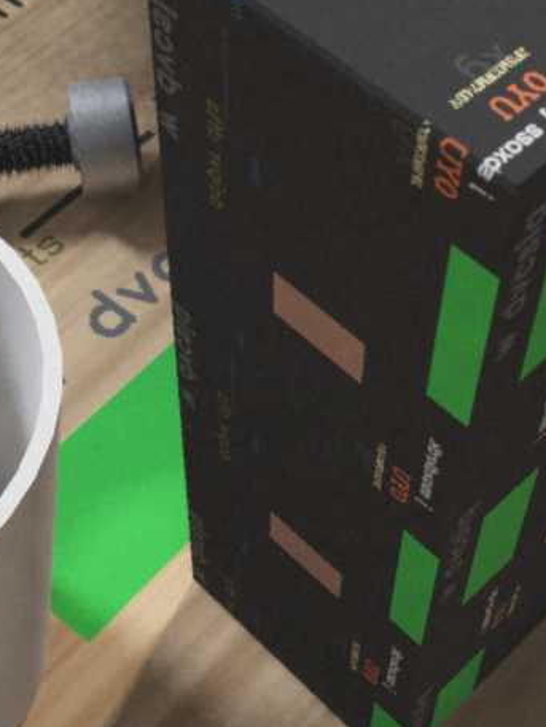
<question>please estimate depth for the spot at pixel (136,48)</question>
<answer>Approx. 0.429 meters.</answer>
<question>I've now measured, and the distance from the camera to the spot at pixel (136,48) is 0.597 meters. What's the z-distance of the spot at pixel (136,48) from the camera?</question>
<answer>0.597 meters.</answer>
